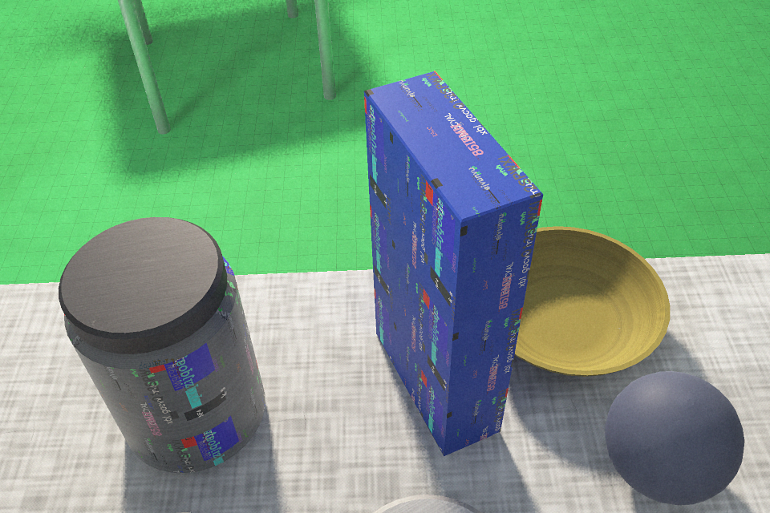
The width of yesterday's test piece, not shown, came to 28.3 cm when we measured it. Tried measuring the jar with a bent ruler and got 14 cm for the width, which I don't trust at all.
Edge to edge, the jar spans 7.8 cm.
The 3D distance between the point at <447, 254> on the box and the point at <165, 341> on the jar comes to 13 cm.
